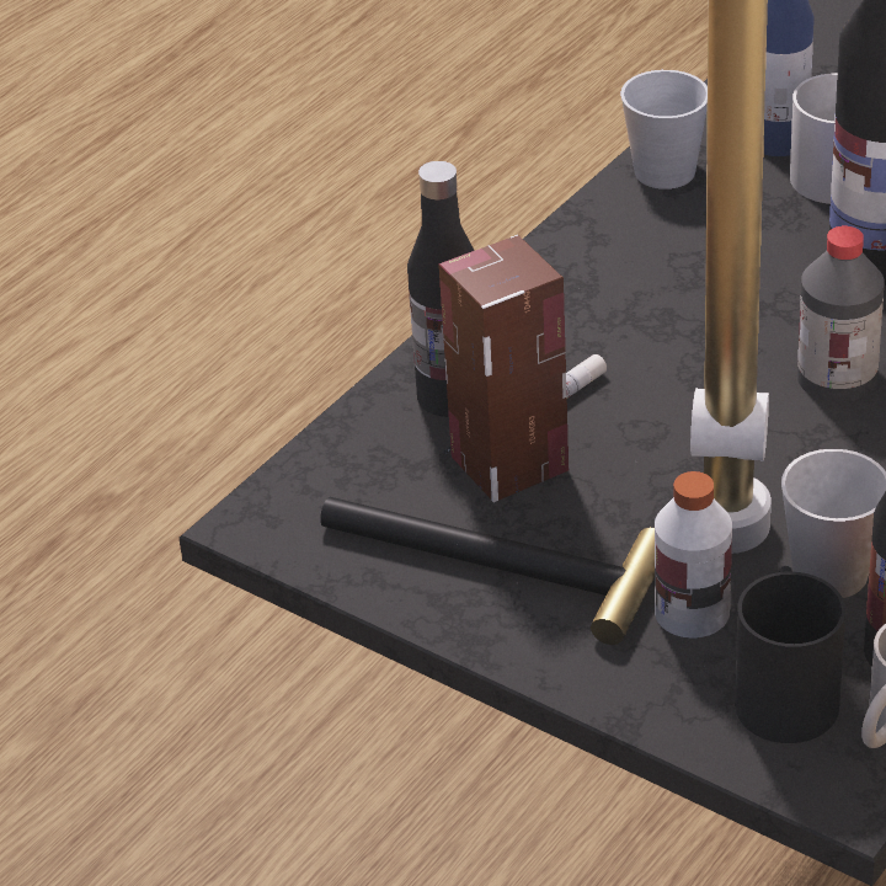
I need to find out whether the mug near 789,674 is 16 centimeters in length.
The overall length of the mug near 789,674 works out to 13 centimeters.
